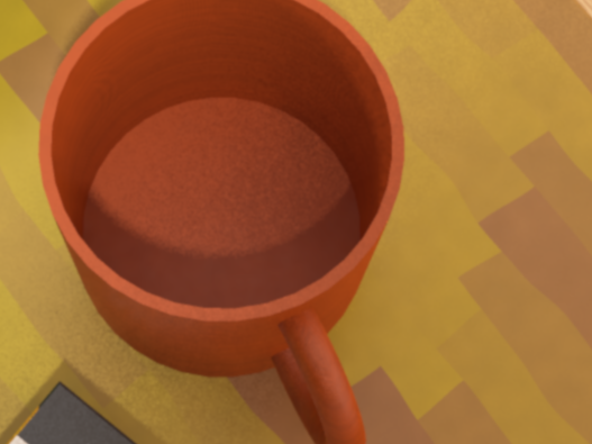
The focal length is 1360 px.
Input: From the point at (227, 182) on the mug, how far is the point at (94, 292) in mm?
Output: It comes to 68 mm.
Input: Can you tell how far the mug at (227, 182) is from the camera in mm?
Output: The camera is 407 mm from the mug at (227, 182).
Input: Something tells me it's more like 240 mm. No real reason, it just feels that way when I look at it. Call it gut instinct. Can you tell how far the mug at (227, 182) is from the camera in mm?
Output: 407 mm from the camera.
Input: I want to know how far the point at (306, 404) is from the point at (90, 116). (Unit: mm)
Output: About 98 mm, straight-line.
